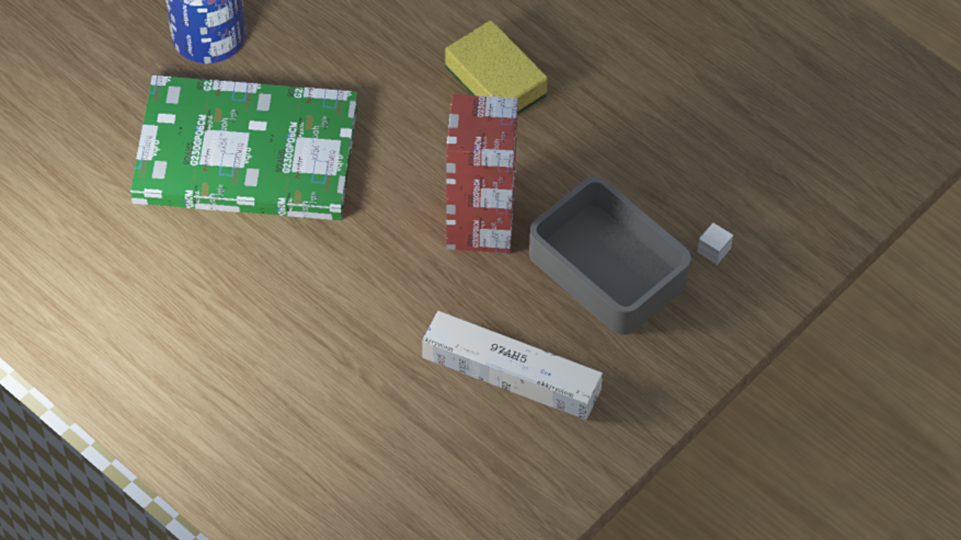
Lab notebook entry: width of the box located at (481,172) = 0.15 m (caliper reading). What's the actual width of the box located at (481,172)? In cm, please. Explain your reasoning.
True size ≈ 15.0 cm (as stated)
So the width is 15.0 cm.
